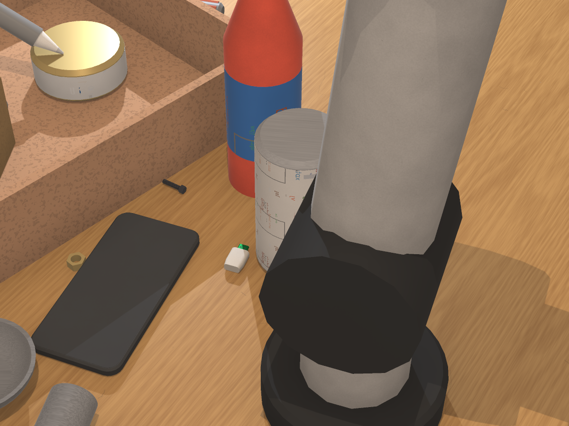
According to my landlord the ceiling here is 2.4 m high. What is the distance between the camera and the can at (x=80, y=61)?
About 0.935 m.
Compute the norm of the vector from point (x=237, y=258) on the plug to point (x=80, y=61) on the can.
Roughly 0.258 m.
